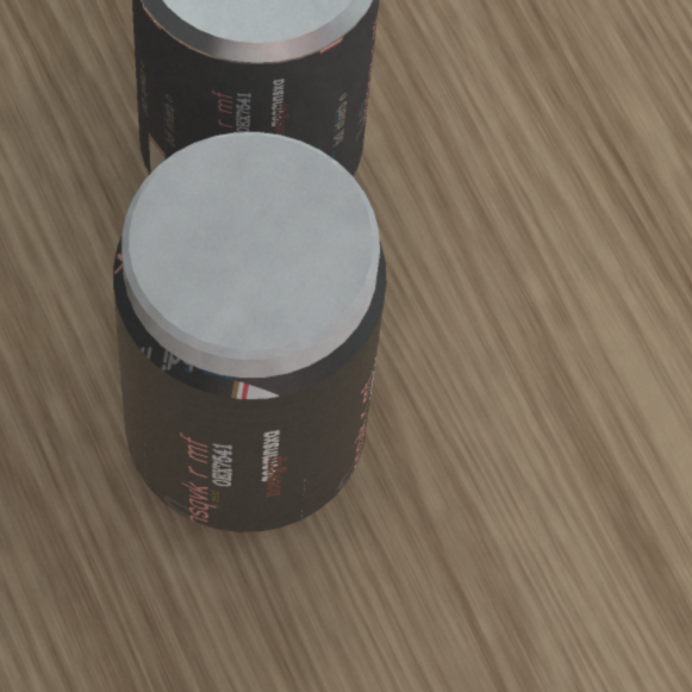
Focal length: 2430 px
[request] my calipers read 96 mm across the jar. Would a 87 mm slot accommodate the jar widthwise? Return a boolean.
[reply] False
